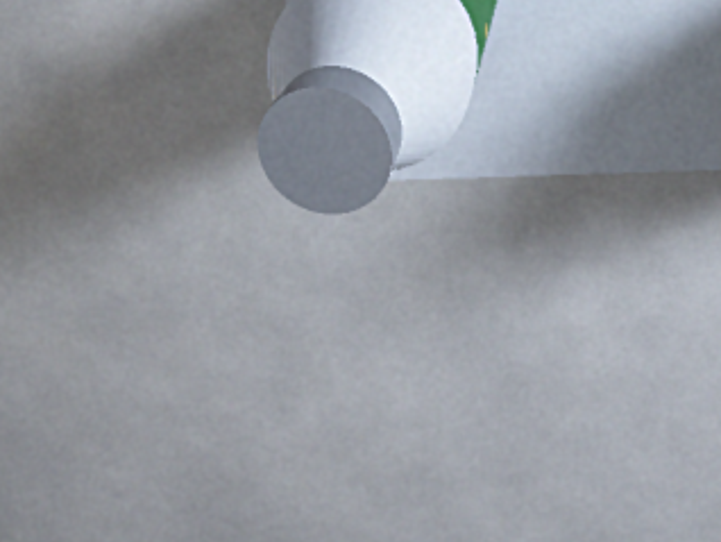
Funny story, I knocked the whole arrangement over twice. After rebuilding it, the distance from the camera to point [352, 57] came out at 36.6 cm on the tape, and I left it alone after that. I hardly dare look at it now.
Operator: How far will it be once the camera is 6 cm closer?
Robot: That comes to 30.6 cm.
